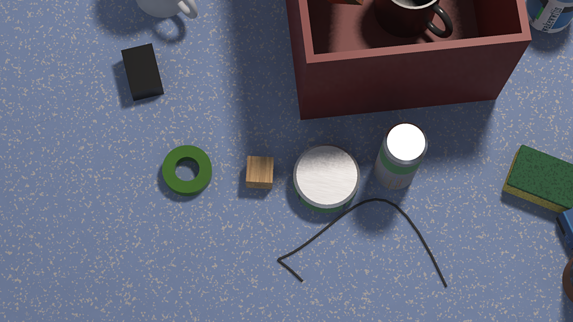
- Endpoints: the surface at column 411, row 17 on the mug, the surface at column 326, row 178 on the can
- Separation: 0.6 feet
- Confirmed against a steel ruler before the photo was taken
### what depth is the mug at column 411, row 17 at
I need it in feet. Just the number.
4

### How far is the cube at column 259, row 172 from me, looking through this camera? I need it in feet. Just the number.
4

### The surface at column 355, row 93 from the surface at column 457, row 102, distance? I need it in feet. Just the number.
0.4

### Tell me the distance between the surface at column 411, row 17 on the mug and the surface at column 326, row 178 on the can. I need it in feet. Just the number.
0.6

